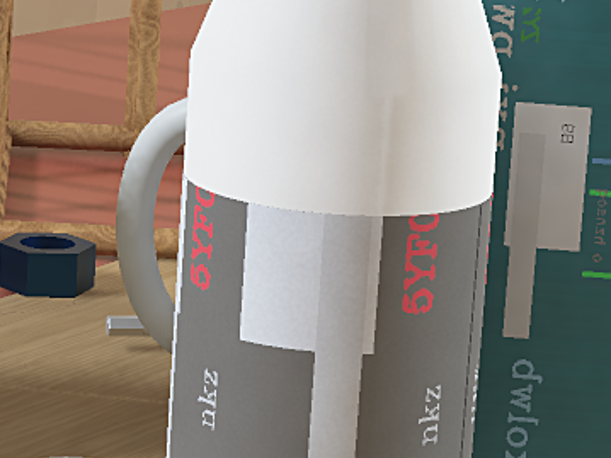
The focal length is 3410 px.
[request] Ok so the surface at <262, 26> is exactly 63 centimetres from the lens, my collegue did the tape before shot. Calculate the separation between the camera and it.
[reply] 63 centimetres
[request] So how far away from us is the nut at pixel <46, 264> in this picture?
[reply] 100.5 centimetres
